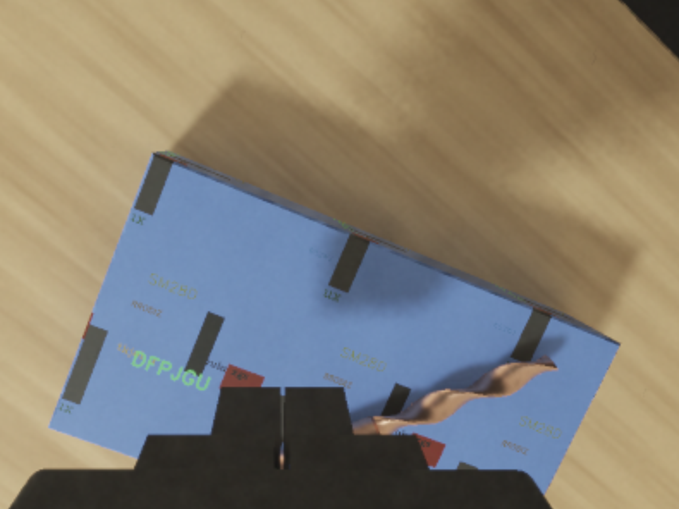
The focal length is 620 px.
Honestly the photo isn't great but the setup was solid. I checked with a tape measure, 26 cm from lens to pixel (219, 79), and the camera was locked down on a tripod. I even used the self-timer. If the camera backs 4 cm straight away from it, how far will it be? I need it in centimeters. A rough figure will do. 30 cm
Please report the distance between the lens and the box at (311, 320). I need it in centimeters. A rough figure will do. 24 cm
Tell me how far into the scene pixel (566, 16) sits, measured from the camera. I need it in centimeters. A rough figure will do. 28 cm
